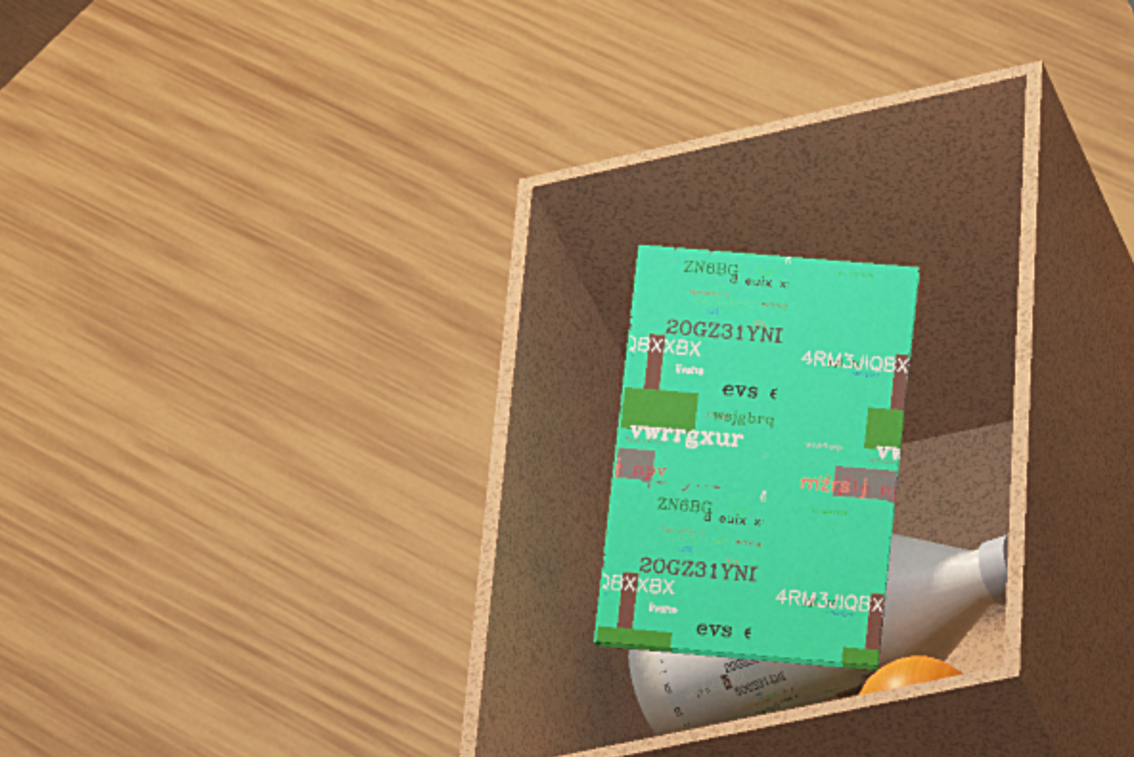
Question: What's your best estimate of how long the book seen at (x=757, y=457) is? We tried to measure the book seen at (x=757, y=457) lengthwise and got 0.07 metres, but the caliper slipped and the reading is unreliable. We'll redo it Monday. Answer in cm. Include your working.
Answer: Distance from the camera: about 330.9 cm
Opposite edges: (735, 658), (777, 258)
Size in the image = sqrt((777 - 735)^2 + (658 - 258)^2) = 402 px
Focal length: about 7280 px
True size = distance from the camera * size in the image / focal length = 330.9 * 402 / 7280 = 18.3 cm
